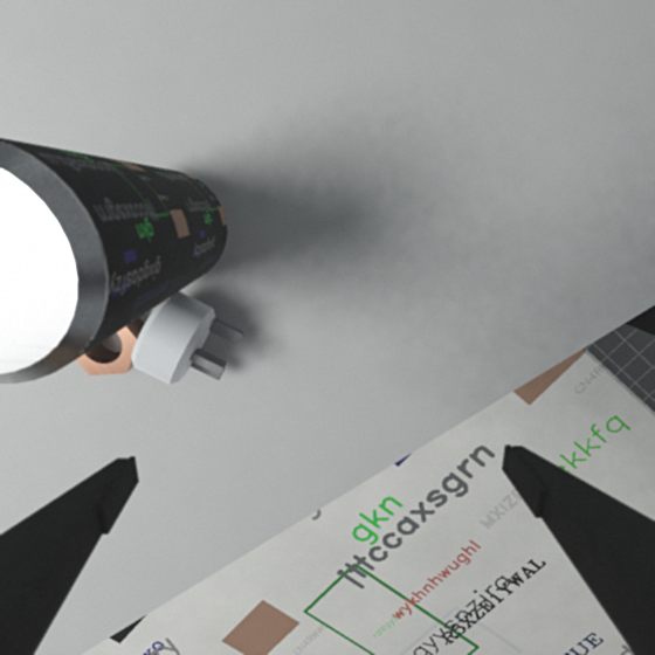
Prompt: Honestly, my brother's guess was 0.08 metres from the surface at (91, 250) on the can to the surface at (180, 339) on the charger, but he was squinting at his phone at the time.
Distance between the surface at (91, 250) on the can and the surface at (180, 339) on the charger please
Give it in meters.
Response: 0.1

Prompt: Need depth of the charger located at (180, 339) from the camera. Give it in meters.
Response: 0.19

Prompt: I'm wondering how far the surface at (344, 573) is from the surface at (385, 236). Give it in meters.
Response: 0.21

